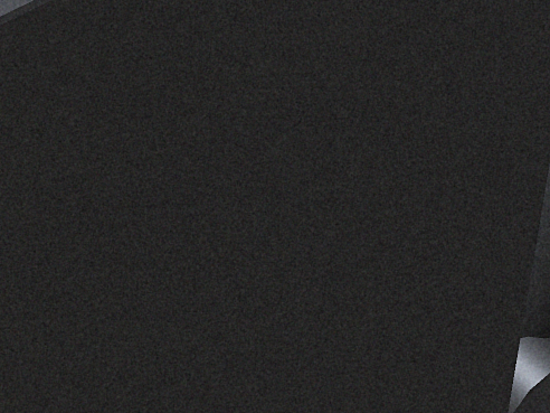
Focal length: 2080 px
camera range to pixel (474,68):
0.5m
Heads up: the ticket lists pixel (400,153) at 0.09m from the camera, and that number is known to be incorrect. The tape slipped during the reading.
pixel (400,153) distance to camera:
0.5m
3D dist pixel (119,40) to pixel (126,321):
0.07m
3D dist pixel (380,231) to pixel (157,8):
0.13m
